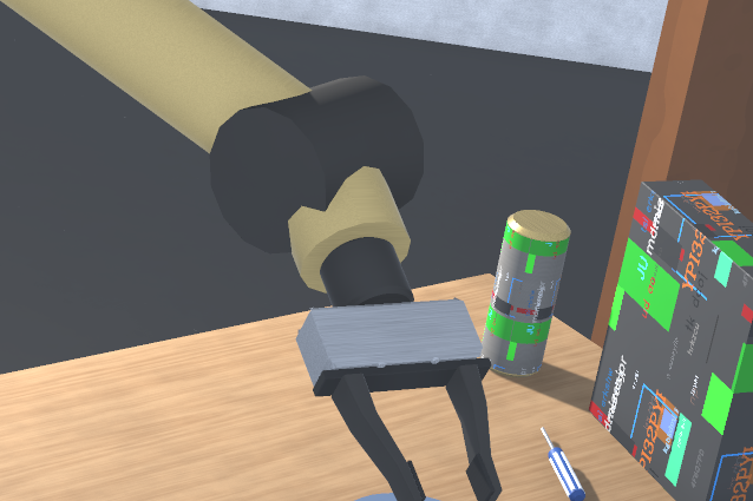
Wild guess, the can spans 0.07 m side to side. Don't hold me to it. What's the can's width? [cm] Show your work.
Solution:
Depth: about 221.4 cm
Endpoints: (494, 287), (555, 300)
Size in the image = sqrt((555 - 494)^2 + (300 - 287)^2) = 62 px
Focal length: about 2690 px
Physical size = depth * size in the image / focal length = 221.4 * 62 / 2690 = 5.1 cm
